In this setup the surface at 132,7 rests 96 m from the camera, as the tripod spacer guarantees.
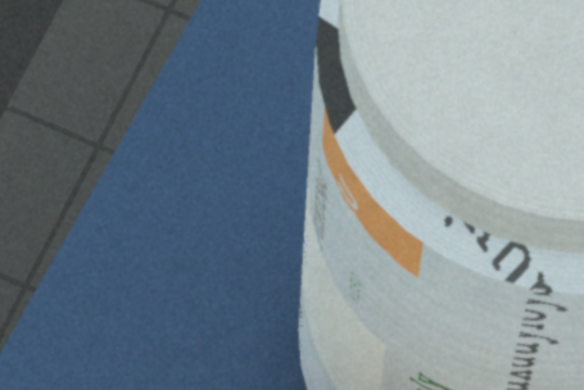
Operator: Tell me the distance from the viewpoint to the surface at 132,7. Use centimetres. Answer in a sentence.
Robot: That 96 m doesn't fit this picture. I'd estimate 96.3 cm.
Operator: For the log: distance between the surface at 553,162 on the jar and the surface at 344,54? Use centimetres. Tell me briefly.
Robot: Roughly 3.2 cm in a straight line.
